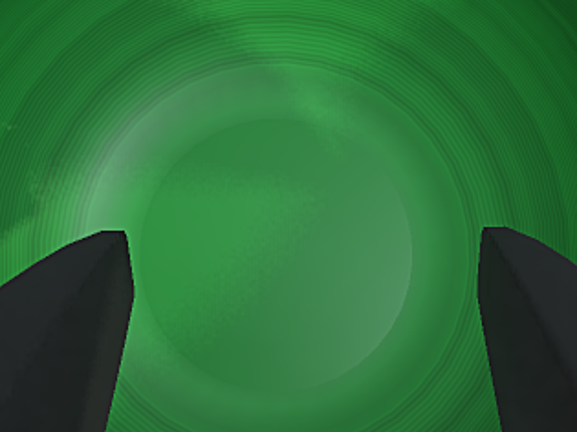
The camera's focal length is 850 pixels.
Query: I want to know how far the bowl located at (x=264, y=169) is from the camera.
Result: 175 mm
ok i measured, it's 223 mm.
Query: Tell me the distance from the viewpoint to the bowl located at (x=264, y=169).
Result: 223 mm
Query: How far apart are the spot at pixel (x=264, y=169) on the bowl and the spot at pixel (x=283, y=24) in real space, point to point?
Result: 38 mm
